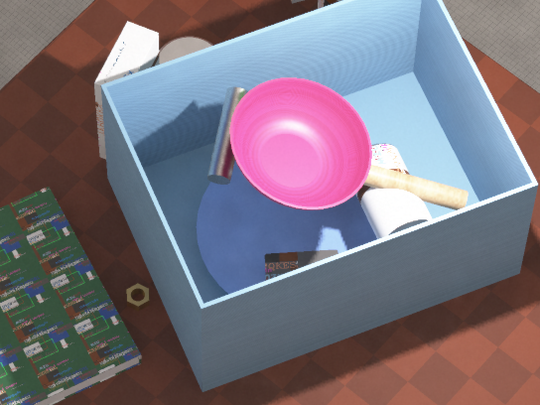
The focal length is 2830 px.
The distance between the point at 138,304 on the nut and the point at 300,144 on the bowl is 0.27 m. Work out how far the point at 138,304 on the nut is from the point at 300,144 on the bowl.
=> It's 0.27 m, as stated.
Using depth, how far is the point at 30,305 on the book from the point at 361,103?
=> It comes to 0.48 m.
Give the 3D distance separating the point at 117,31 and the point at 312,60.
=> It comes to 0.28 m.
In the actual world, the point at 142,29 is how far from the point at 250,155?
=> Straight line: 0.21 m.
